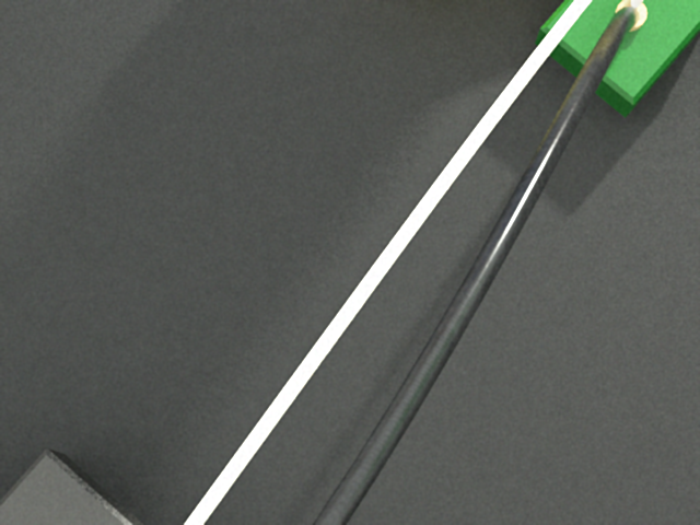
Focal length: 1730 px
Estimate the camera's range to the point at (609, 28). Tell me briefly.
Around 68.4 cm.
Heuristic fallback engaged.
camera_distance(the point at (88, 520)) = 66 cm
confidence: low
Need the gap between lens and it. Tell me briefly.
67.8 cm.
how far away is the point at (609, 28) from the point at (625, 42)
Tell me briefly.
5 cm or so.
